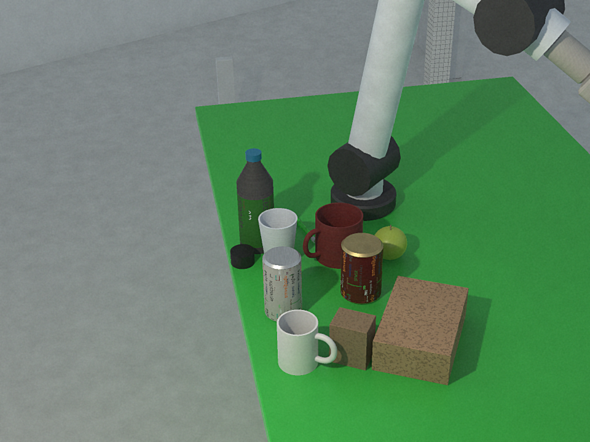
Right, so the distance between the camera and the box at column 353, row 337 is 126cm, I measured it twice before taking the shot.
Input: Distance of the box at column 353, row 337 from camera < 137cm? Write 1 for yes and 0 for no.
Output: 1
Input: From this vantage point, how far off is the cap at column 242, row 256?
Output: The camera is 149cm from the cap at column 242, row 256.
